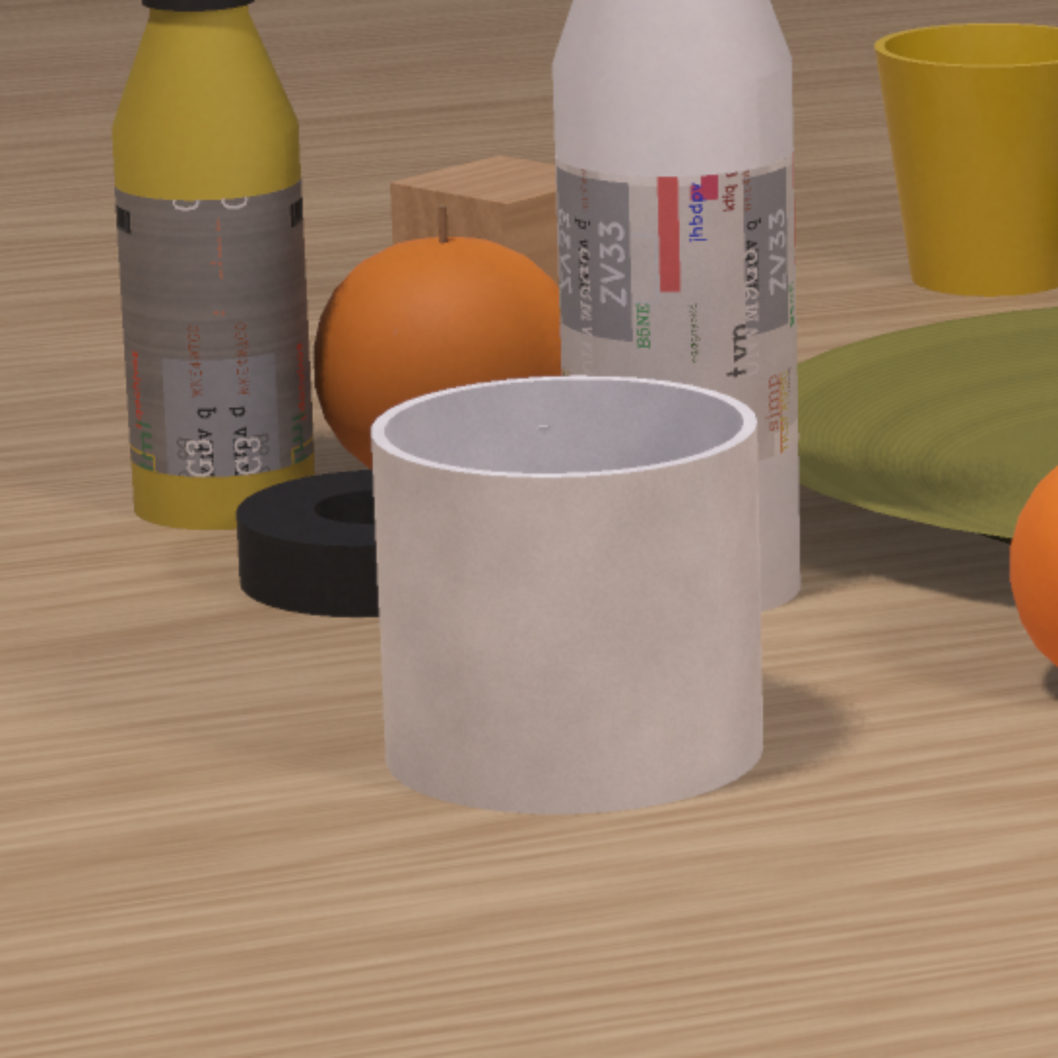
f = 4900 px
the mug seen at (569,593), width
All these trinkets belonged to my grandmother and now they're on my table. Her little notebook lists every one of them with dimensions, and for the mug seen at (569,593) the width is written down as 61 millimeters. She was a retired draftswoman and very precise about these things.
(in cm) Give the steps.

Real size = 6.1 cm (given)
Answer: 6.1 cm
